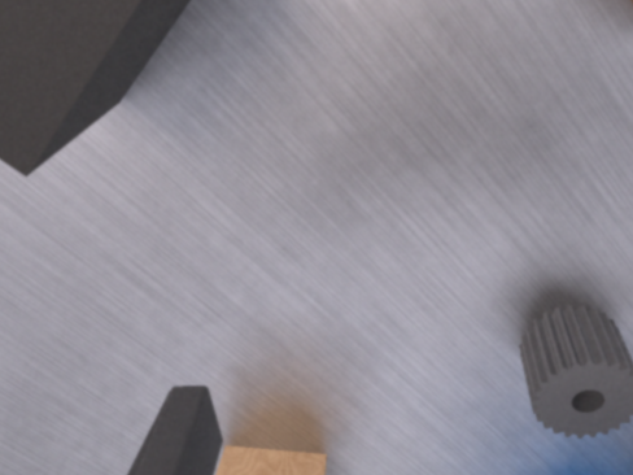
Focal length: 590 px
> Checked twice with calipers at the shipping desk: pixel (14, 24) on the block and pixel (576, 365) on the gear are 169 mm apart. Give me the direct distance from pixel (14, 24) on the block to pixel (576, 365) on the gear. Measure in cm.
The stated value is 16.9cm.
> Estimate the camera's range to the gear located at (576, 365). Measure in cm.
The depth is 17.5cm.
